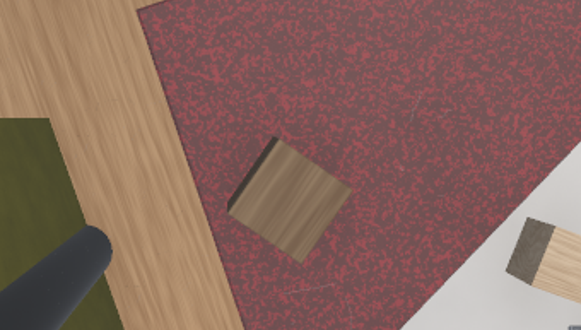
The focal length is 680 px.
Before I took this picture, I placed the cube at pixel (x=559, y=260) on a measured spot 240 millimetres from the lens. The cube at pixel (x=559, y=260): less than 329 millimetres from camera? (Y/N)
Y.
